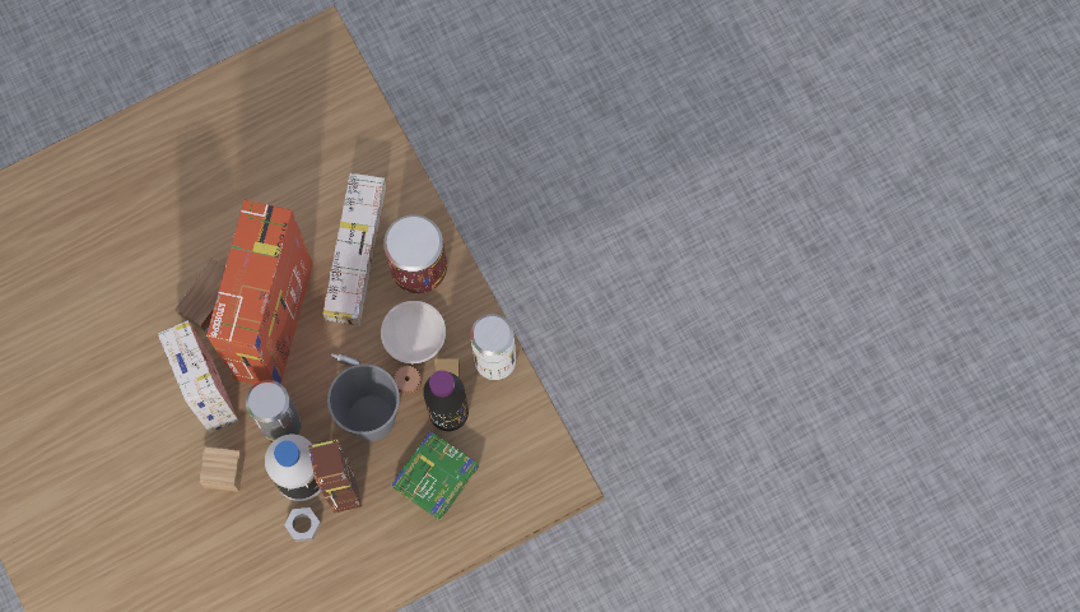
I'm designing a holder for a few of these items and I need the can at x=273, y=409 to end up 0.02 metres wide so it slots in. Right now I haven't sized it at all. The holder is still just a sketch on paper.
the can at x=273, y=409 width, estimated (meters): 0.05
